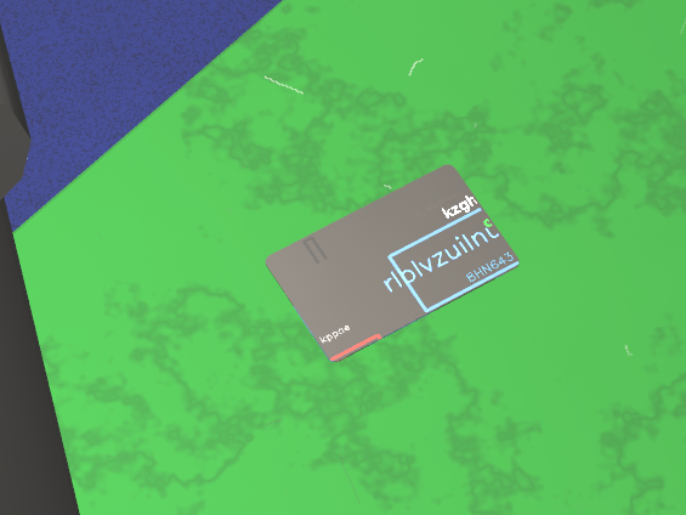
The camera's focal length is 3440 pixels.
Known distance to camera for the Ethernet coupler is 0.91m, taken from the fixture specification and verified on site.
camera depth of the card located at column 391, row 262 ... 1.34m.
